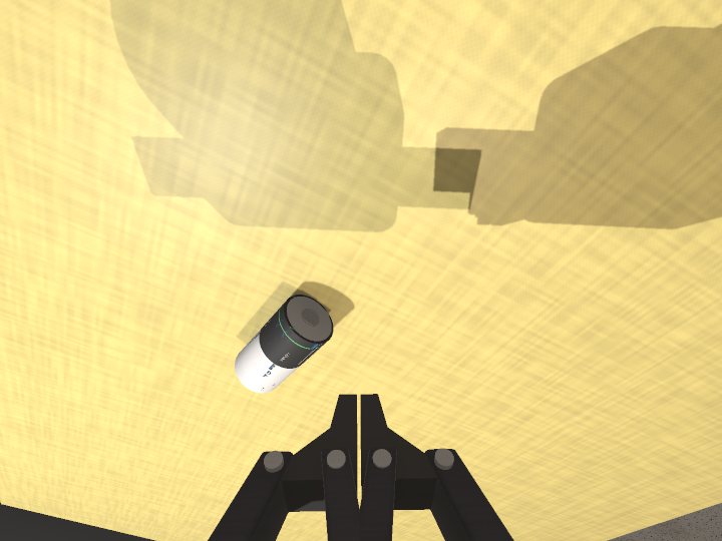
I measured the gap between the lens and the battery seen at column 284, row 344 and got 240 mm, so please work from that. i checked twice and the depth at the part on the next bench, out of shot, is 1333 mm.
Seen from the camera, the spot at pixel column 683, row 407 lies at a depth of 314 mm.
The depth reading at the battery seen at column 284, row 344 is 240 mm.
